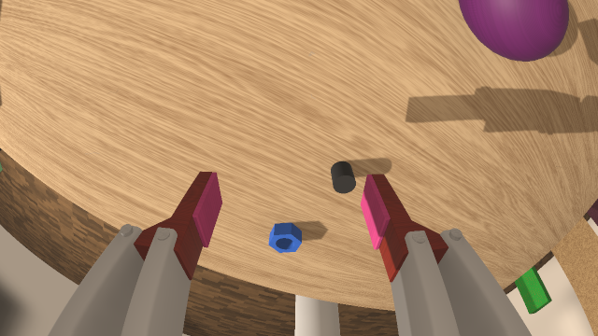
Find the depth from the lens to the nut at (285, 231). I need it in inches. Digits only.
7.9
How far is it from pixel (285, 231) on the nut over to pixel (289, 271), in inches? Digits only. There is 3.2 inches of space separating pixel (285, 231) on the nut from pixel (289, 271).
3.2
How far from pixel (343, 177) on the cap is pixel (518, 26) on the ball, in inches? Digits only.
5.2
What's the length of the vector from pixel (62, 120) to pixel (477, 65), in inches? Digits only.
13.3
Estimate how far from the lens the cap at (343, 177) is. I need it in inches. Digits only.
6.2
